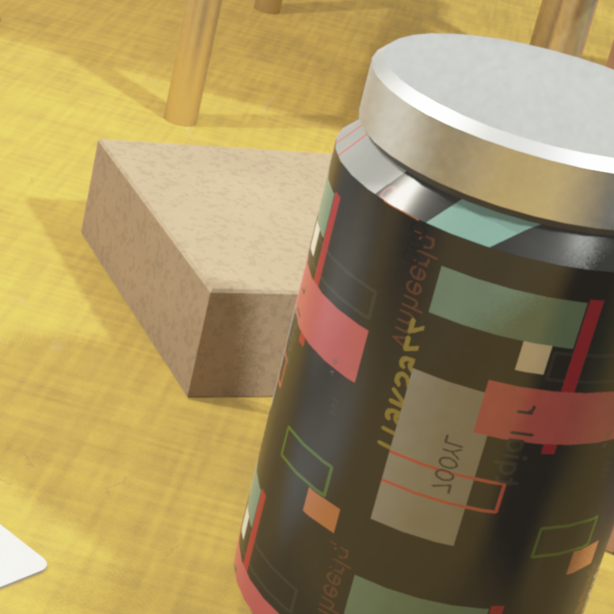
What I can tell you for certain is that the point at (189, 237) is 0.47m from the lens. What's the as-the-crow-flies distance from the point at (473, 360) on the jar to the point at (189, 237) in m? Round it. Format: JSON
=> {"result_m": 0.17}
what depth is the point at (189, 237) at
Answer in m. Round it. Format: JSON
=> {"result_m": 0.47}
